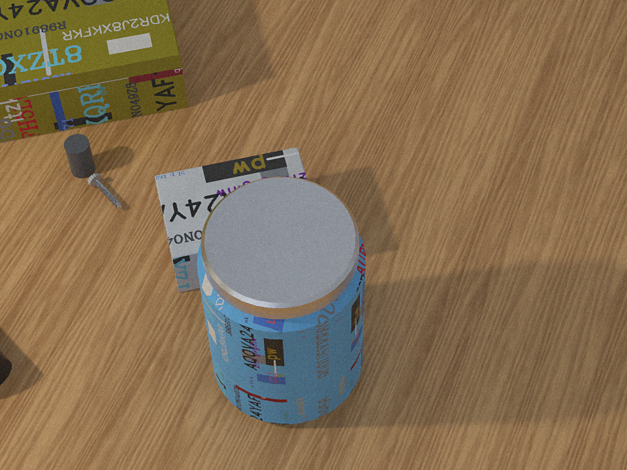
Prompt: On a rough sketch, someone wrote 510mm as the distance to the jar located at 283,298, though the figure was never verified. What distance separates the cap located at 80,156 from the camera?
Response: 852mm

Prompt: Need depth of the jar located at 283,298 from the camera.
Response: 662mm

